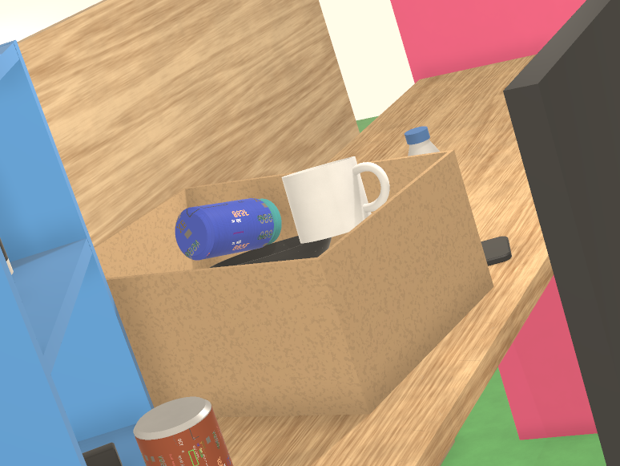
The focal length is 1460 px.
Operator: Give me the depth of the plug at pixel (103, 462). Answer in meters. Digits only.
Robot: 1.45
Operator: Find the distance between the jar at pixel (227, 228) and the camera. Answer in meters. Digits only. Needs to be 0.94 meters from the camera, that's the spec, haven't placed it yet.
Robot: 1.68
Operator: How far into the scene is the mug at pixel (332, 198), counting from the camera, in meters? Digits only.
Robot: 1.6
